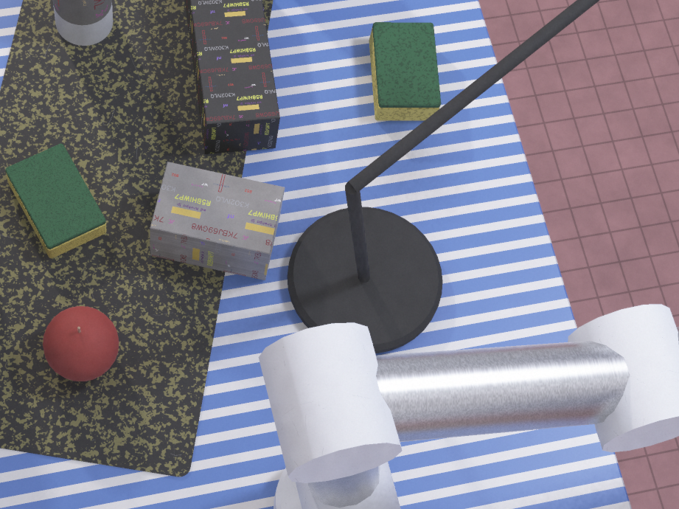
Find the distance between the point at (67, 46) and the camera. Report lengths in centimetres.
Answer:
157.6 cm.
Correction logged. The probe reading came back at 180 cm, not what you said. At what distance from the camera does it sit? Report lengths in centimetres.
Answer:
180 cm.
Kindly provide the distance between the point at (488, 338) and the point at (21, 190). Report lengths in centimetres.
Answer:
55.1 cm.
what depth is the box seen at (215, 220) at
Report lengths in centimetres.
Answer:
164.7 cm.
